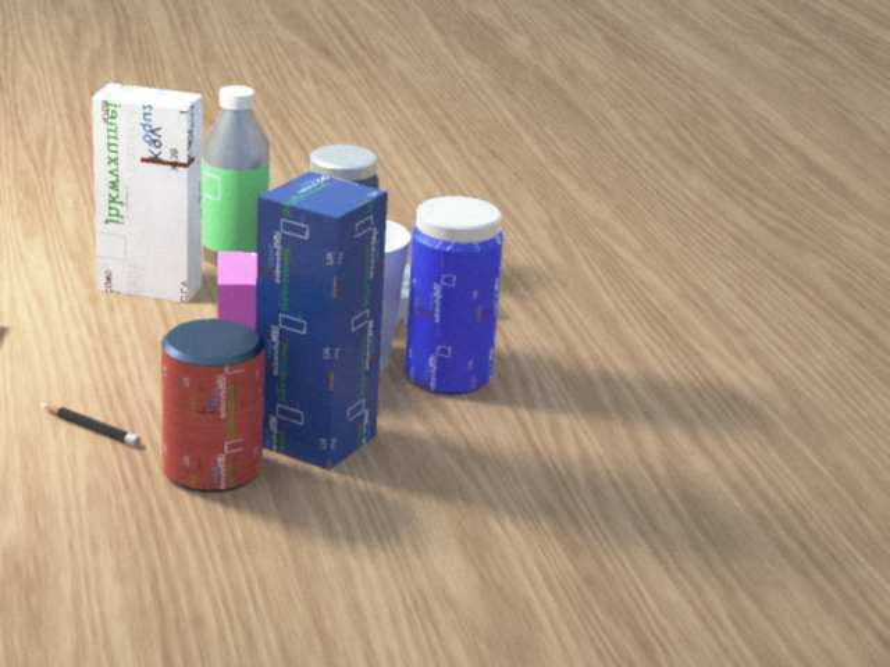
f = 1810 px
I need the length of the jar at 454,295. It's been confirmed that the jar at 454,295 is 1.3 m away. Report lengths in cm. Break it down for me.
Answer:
Distance ≈ 130.0 cm (given)
Edges: (448, 394), (459, 197)
Apparent size = sqrt((459 - 448)^2 + (394 - 197)^2) = 197 px
Physical size = distance * apparent size / focal length = 130.0 * 197 / 1810 = 14.1 cm
